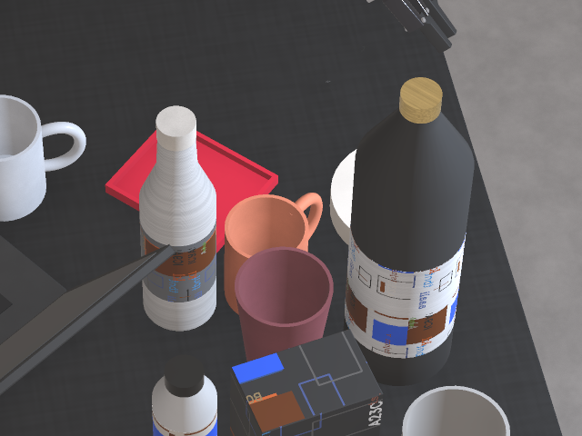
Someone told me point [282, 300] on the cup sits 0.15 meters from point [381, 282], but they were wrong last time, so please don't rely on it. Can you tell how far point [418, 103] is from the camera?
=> 1.8 meters
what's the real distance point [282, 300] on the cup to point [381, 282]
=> 0.12 meters
